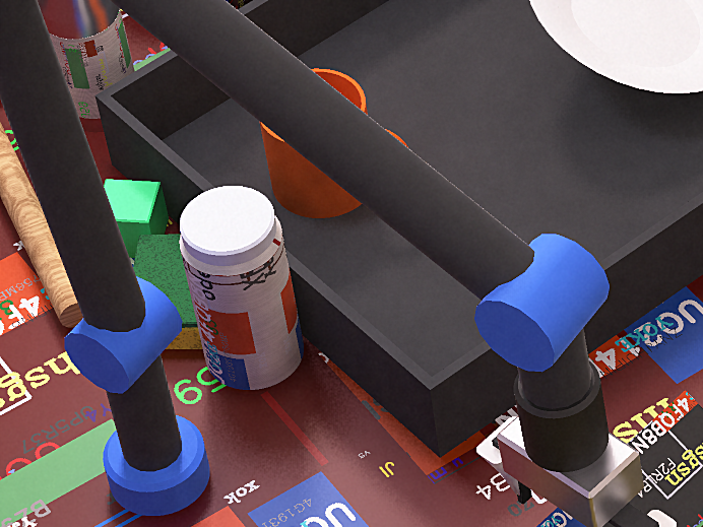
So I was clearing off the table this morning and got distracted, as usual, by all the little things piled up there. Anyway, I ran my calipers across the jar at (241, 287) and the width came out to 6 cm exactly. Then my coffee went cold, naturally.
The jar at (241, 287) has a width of 6 cm.
